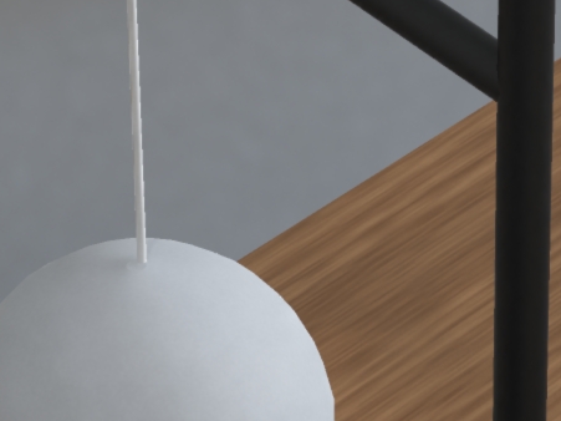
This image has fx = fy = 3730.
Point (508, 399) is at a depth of 22.3 inches.
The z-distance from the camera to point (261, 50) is 117.6 inches.
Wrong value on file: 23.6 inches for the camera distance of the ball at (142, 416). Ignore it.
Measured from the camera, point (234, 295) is 24.7 inches away.
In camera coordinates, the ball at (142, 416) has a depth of 24.1 inches.
